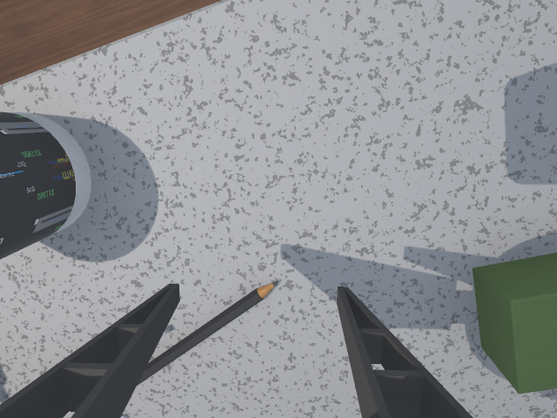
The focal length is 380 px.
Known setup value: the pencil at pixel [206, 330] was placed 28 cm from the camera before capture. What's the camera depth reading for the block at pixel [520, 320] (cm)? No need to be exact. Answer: Roughly 22 cm.
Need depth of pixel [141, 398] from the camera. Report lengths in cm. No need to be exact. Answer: Roughly 31 cm.
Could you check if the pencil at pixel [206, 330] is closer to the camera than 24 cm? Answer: No.
